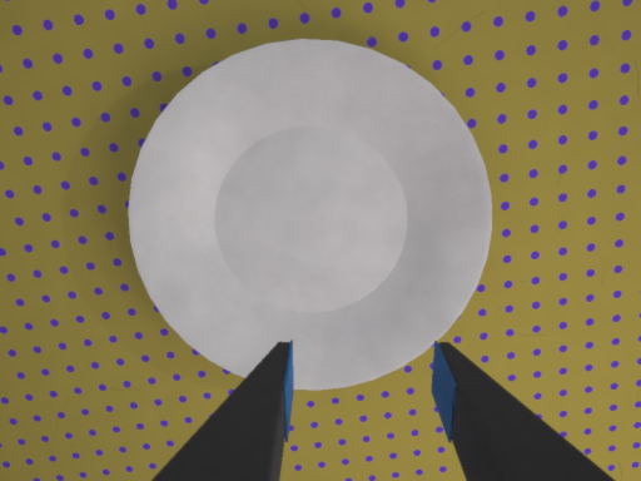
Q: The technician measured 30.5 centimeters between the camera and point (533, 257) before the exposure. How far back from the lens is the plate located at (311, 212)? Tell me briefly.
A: The z-distance from the camera to the plate located at (311, 212) is 29.2 centimeters.
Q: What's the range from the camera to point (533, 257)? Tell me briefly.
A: The camera sees point (533, 257) at a depth of 30.5 centimeters.
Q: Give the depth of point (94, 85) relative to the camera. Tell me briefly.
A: The distance from the camera to point (94, 85) is 27.4 centimeters.
